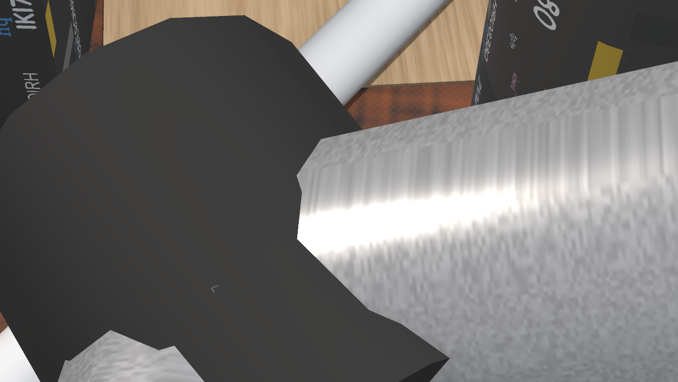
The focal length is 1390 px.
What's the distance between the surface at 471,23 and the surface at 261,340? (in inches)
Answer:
11.4 inches
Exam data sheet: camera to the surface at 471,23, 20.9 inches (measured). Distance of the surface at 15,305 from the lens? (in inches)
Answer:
11.6 inches
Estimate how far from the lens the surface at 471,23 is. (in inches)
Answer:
20.9 inches
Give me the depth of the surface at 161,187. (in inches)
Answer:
10.7 inches
